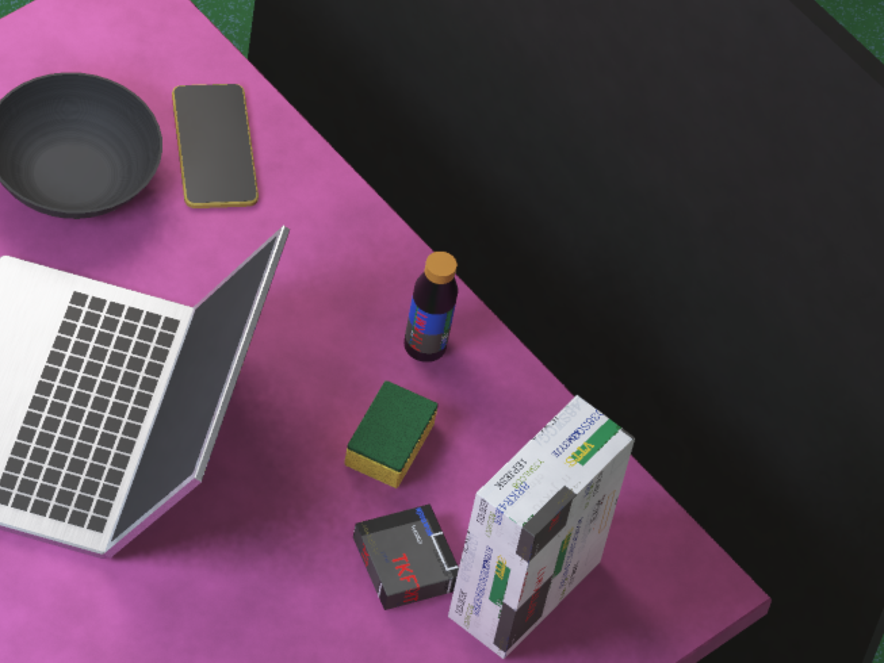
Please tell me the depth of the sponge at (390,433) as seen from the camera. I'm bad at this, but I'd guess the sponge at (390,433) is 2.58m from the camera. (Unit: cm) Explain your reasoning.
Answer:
True span ~ 9.5 cm
Edges: (367, 474), (414, 393)
Span in the image = sqrt((414 - 367)**2 + (474 - 393)**2) = 94 px
Focal length ~ 4030 px
Depth = focal length * true span / span in the image = 4030 * 9.5 / 94 = 407.3 cm
